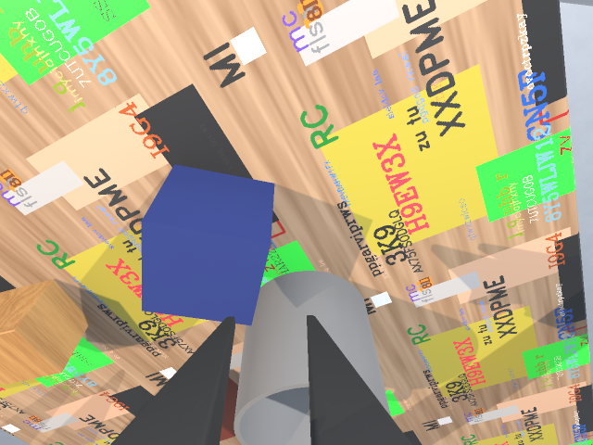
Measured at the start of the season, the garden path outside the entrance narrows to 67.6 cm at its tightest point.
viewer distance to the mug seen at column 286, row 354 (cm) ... 19.8
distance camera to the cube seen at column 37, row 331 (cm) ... 22.8
